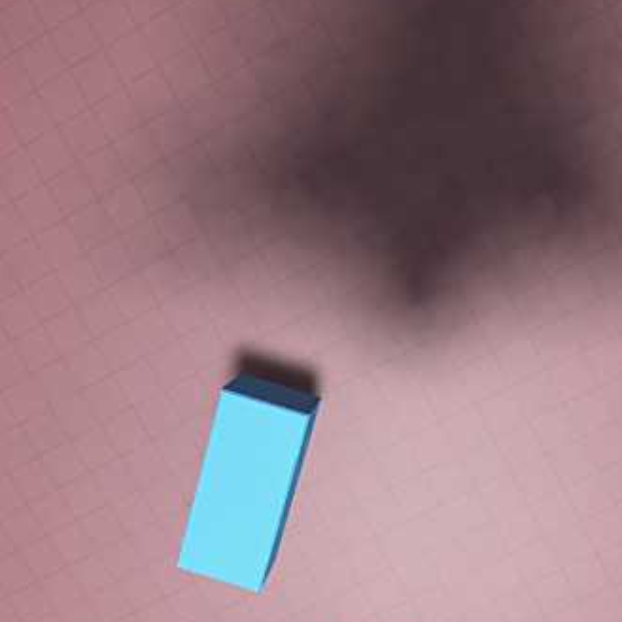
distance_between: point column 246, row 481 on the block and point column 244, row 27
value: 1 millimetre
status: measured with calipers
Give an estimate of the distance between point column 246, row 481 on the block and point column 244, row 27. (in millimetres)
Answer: Roughly 112 millimetres. The 1 millimetre figure must have the wrong number or unit.
